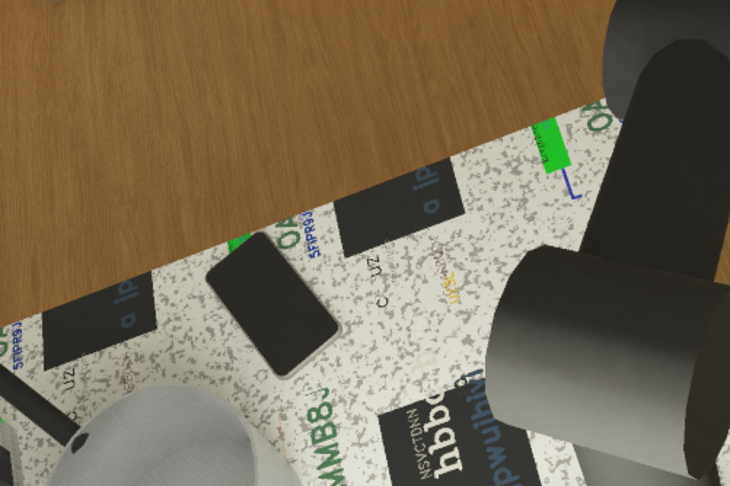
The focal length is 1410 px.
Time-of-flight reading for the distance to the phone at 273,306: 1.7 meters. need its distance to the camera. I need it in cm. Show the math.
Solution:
Distance from the camera ~ 170.0 cm (from the question)
No estimate is needed, so the answer is 170.0 cm.
